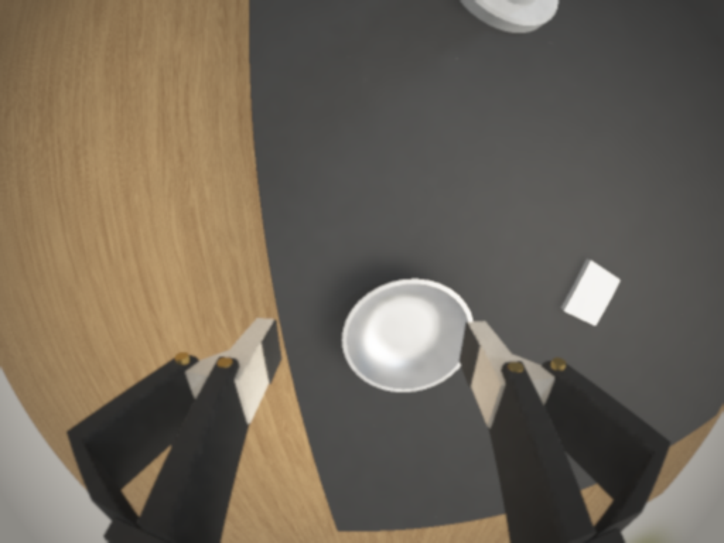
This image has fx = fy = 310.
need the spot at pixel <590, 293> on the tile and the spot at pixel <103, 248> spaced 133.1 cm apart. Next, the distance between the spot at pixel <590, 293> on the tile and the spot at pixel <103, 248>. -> around 174.8 cm
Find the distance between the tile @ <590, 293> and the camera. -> around 24.1 cm
